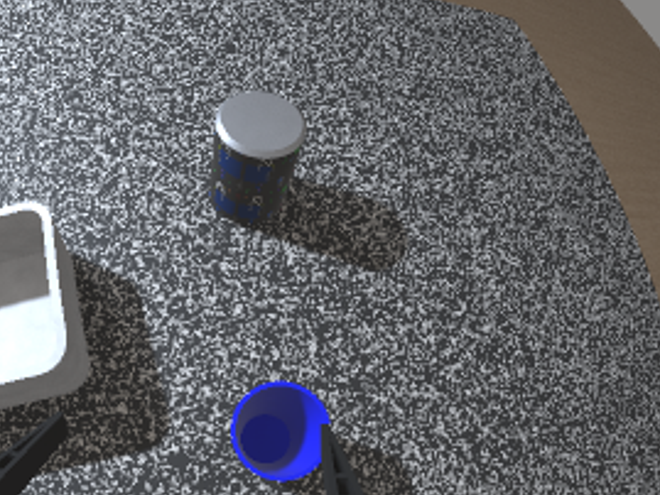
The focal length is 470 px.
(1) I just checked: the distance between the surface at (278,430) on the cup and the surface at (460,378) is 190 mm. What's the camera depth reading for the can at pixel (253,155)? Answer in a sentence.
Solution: The can at pixel (253,155) has a depth from the camera of 358 mm.
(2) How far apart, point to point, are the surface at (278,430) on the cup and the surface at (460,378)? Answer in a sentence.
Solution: Measured point to point, the surface at (278,430) on the cup and the surface at (460,378) are 190 mm apart.
